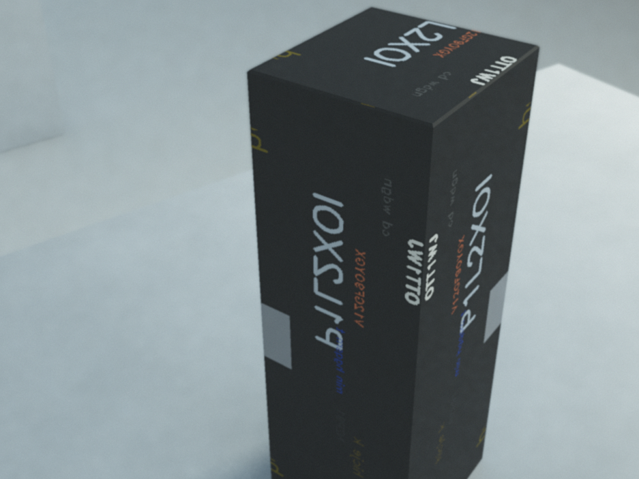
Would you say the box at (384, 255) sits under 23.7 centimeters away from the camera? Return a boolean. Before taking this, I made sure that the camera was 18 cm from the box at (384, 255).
True.
